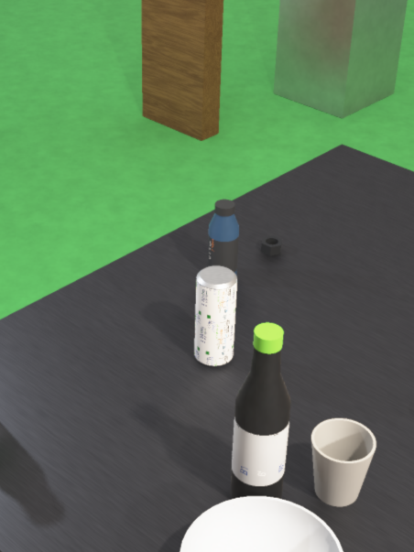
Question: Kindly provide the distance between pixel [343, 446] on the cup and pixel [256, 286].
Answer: It's about 40.6 centimetres.

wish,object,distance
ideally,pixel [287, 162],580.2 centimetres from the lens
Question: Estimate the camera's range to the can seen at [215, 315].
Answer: Estimated at 122.7 centimetres.

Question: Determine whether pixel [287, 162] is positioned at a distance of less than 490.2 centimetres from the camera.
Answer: Yes

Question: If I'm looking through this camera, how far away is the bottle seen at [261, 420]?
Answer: Around 99 centimetres.

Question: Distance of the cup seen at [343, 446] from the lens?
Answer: Its depth is about 109.4 centimetres.

